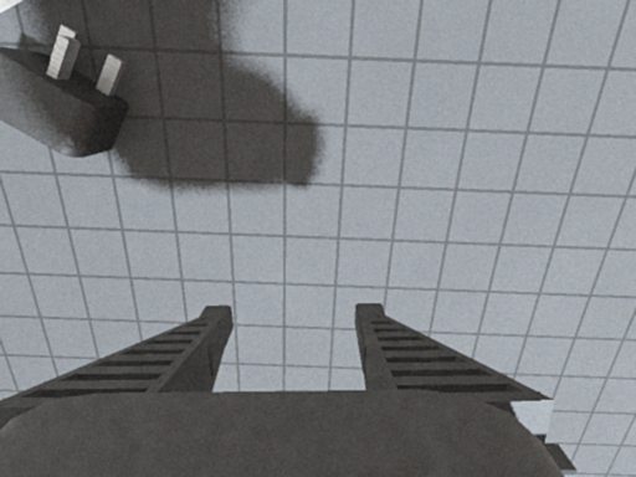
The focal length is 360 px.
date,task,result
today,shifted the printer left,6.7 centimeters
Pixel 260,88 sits 17.9 centimeters from the camera.
